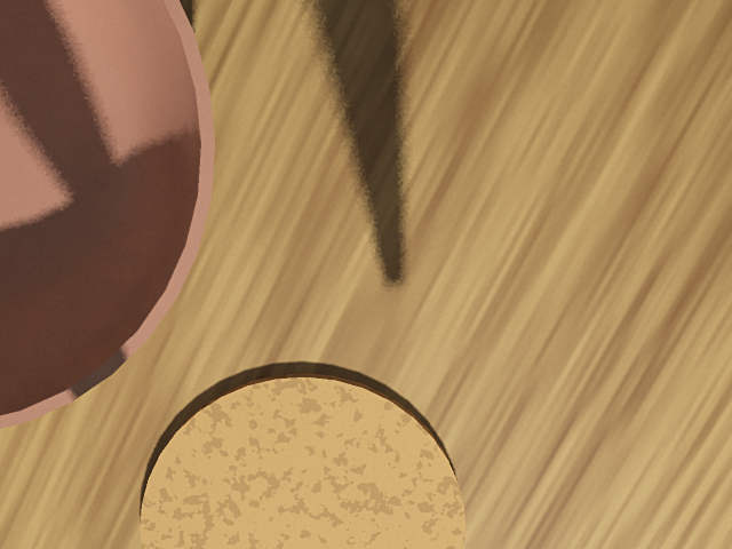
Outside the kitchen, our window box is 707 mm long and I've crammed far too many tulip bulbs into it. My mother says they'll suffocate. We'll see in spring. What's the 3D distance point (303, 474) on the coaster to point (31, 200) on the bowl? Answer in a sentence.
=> The direct distance between point (303, 474) on the coaster and point (31, 200) on the bowl works out to 111 mm.
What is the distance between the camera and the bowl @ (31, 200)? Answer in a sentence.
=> The distance from the camera to the bowl @ (31, 200) is 186 mm.
